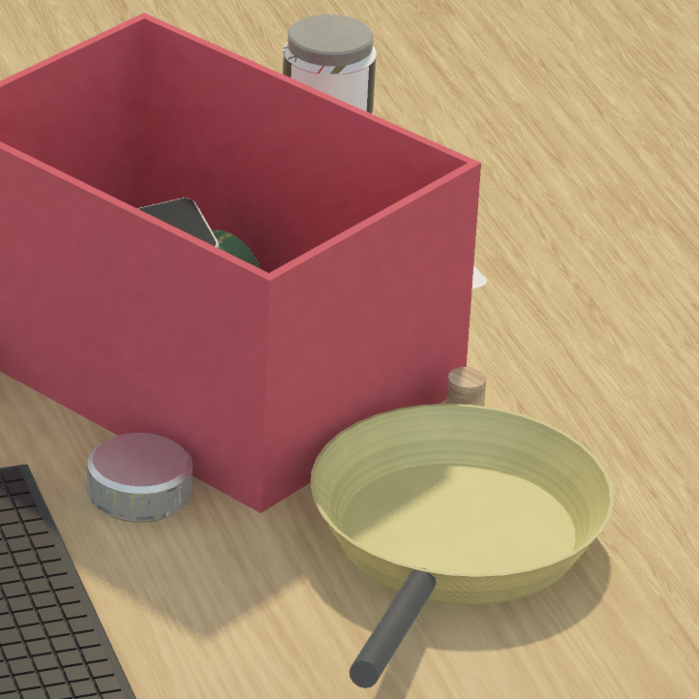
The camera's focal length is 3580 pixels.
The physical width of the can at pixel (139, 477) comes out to 0.08 metres.
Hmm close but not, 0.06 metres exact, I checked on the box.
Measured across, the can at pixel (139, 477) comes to 0.06 metres.
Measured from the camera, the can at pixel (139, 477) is 2.05 metres away.
